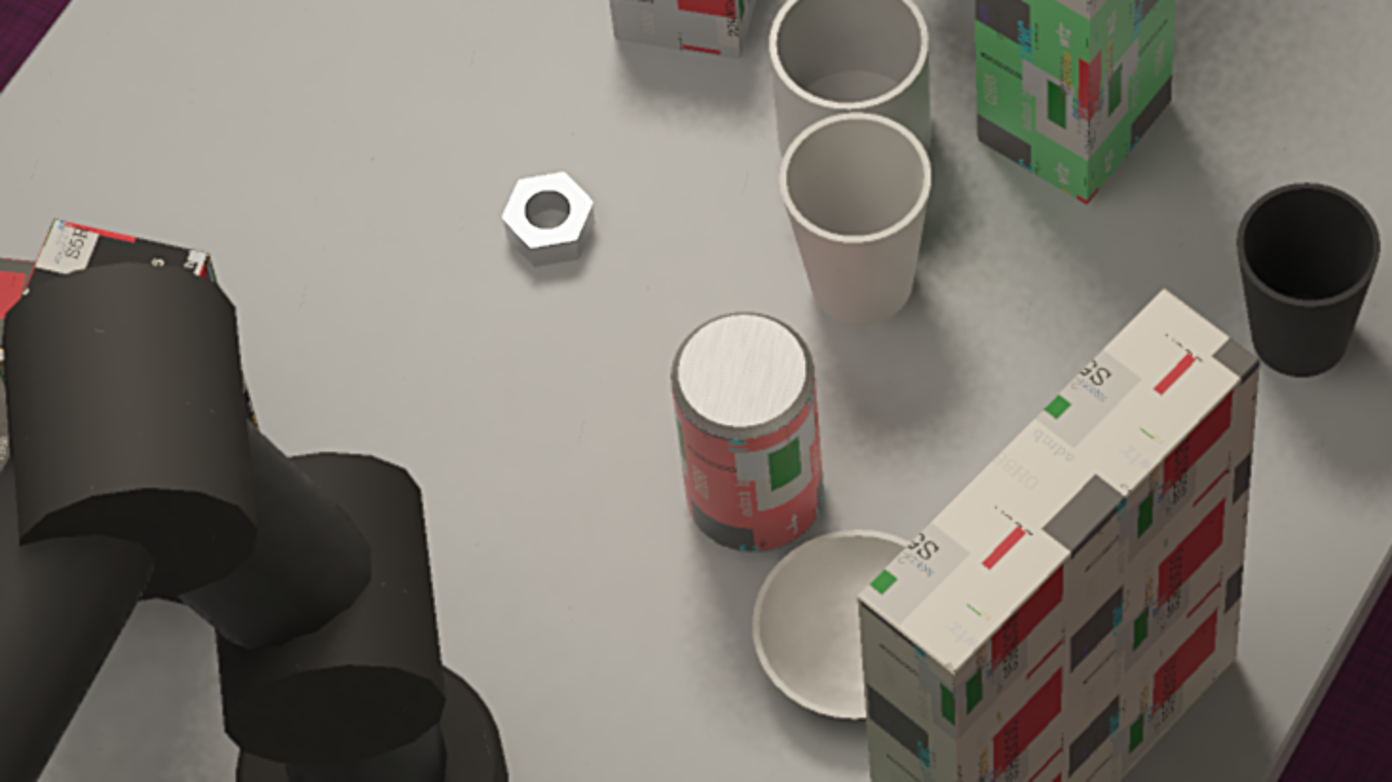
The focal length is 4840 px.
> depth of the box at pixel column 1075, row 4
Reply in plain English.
2.25 meters or so.
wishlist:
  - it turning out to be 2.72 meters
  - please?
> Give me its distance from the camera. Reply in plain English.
Roughly 2.25 meters.
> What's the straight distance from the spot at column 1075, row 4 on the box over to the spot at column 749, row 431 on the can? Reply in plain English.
About 0.25 meters.
